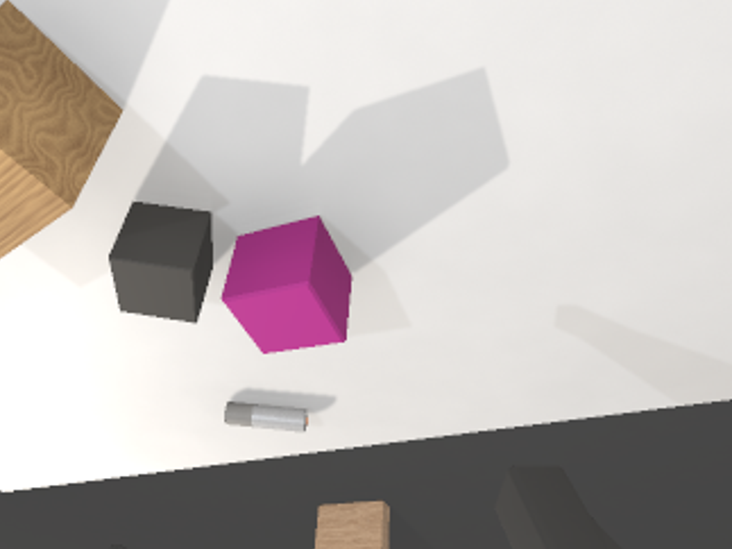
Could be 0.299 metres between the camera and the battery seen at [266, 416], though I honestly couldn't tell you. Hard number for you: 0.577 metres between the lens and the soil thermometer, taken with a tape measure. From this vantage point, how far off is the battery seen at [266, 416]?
0.38 metres
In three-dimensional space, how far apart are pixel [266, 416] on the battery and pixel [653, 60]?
0.265 metres
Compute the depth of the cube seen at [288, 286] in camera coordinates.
0.246 metres
